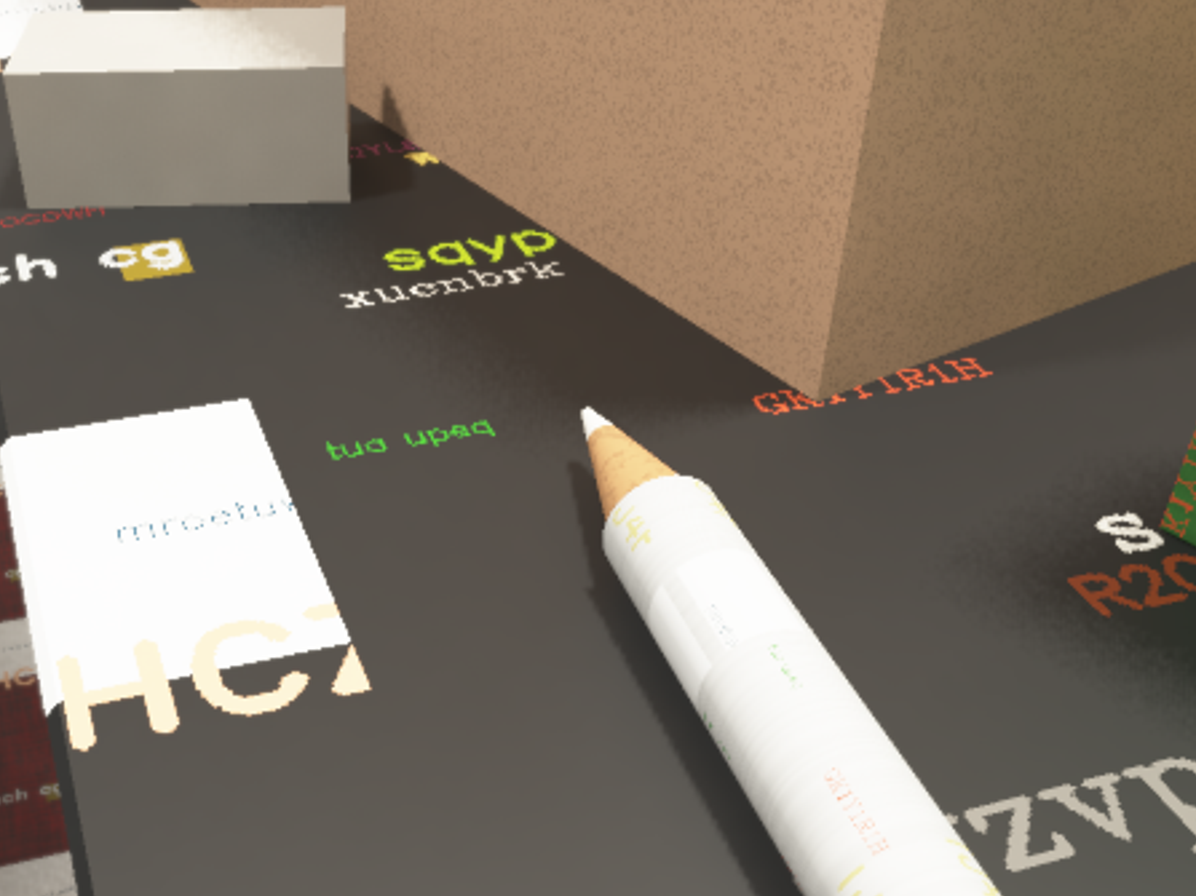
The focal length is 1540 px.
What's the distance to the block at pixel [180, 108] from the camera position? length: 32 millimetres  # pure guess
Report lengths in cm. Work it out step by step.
True span ≈ 6.9 cm
Opposite edges: (12, 111), (347, 104)
Span in pixels = √((347 - 12)² + (111 - 104)²) = 335 px
Depth = focal length · true span / span in pixels = 1540 · 6.9 / 335 = 31.7 cm
